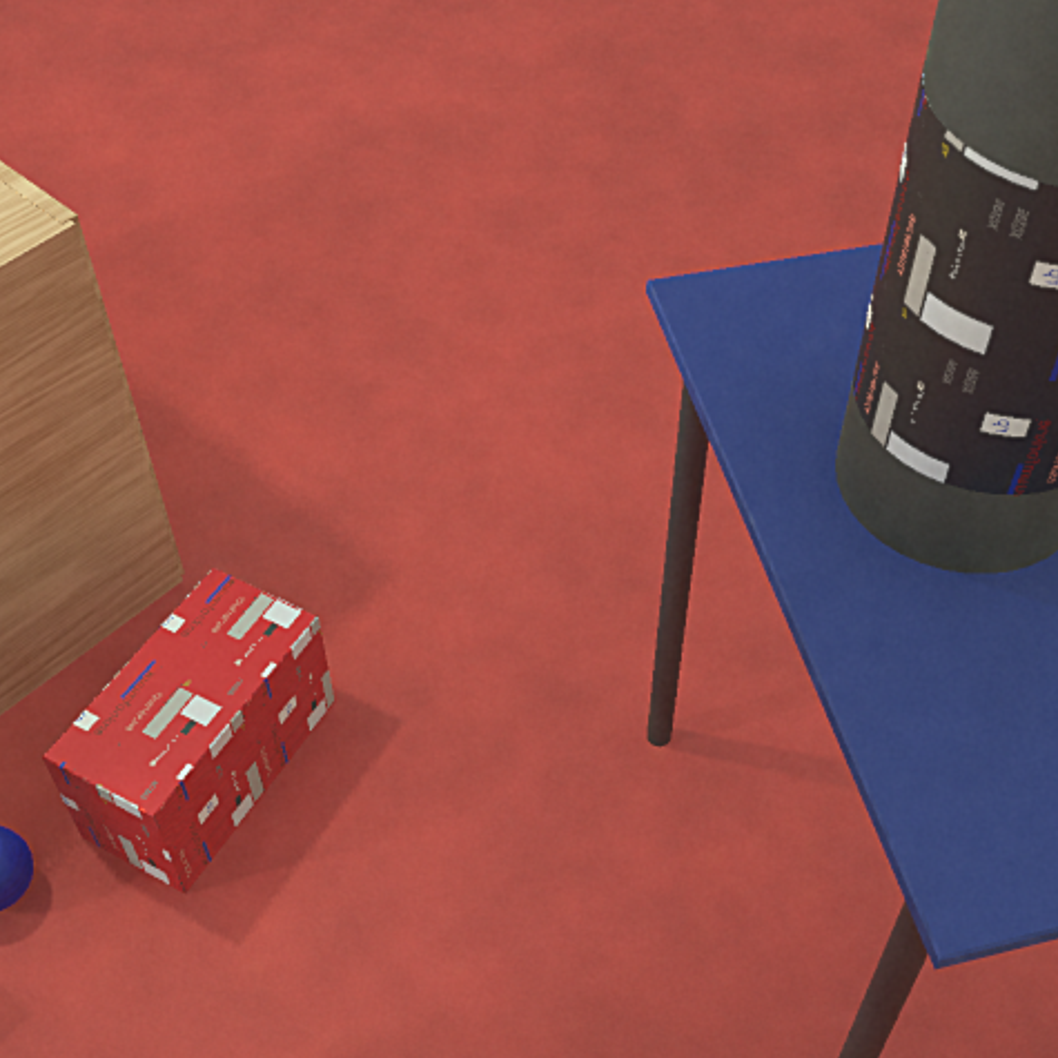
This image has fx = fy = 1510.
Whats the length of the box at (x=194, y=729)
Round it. Roughly 15 centimeters.
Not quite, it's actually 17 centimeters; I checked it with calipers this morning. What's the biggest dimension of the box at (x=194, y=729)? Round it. 17 centimeters.
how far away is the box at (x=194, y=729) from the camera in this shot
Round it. Roughly 81 centimeters.
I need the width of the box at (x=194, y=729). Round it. Roughly 11 centimeters.
